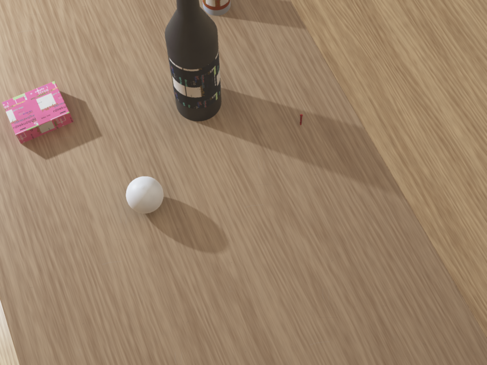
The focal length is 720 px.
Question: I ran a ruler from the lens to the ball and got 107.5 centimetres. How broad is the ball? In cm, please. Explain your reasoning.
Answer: Distance from the camera ≈ 107.5 cm, as given
Endpoints: (126, 194), (163, 194)
Size in pixels = 163 - 126 = 37 px
Actual size = distance from the camera * size in pixels / focal length = 107.5 * 37 / 720 = 5.5 cm
